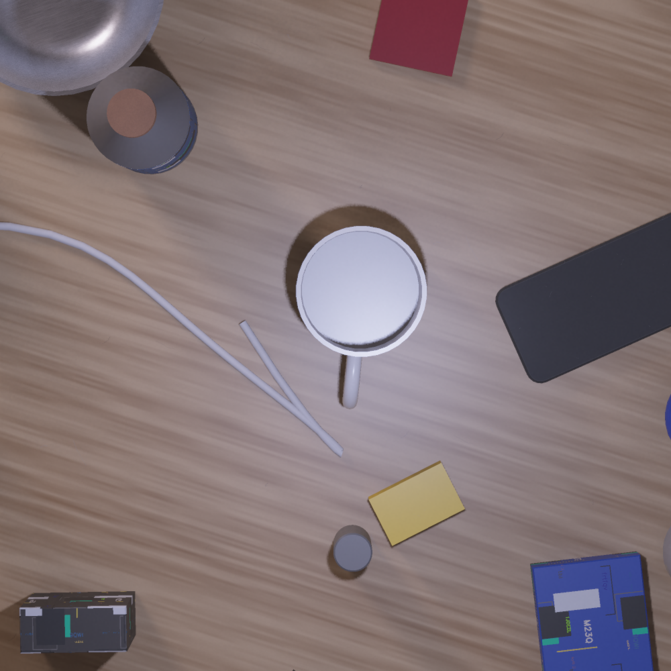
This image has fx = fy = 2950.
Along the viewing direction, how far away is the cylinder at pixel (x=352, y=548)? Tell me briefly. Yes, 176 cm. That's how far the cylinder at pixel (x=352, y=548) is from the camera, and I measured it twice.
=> Depth: 176 cm.
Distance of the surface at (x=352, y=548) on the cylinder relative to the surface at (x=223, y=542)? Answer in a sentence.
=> I get 10 cm.
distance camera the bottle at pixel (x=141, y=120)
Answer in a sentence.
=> It's 163 cm away.
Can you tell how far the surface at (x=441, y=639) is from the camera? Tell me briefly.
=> 182 cm from the camera.
